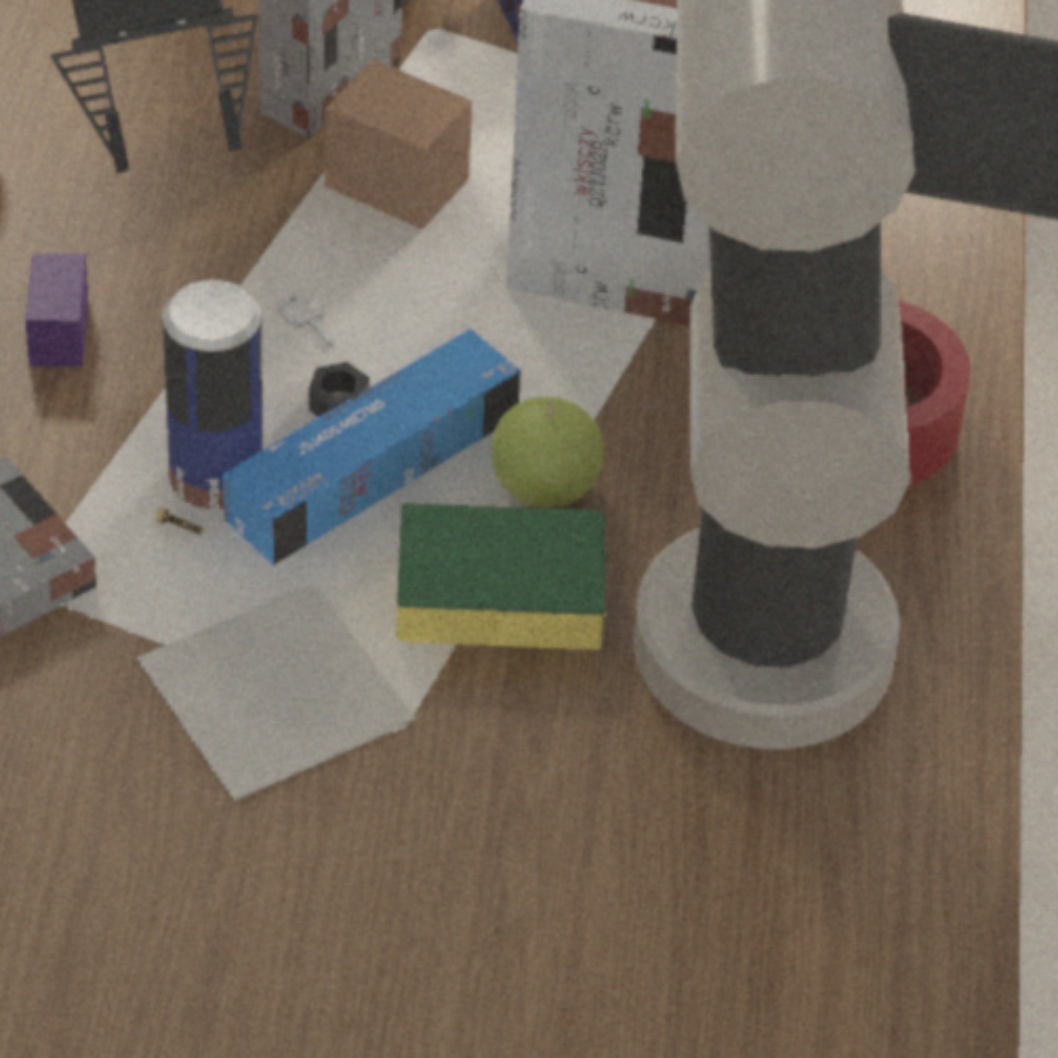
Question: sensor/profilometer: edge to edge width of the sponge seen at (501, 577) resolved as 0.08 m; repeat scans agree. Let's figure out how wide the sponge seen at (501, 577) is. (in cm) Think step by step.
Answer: True size = 8.0 cm (from the question)
So the width is 8.0 cm.
